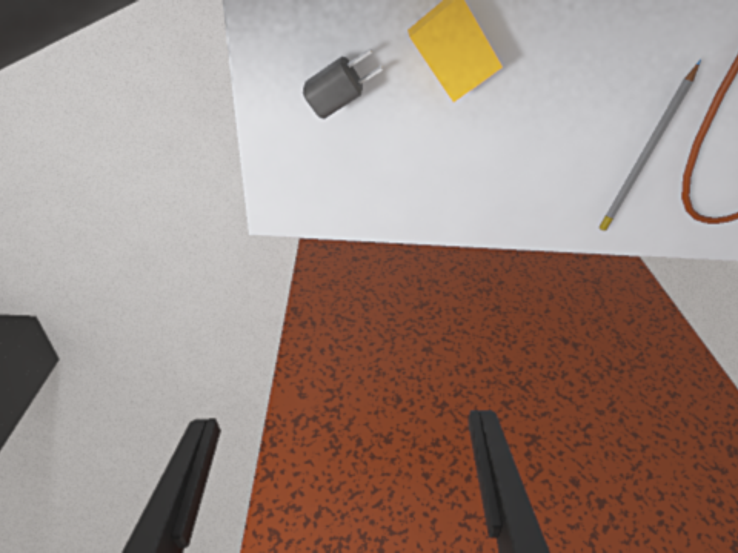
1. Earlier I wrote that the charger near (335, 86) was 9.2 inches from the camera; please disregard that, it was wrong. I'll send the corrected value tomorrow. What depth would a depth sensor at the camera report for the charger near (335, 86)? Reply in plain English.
Looks like 12 inches.
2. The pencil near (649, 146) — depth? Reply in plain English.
Roughly 13.8 inches.
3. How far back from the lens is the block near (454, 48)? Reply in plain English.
The block near (454, 48) sits about 11.6 inches away.
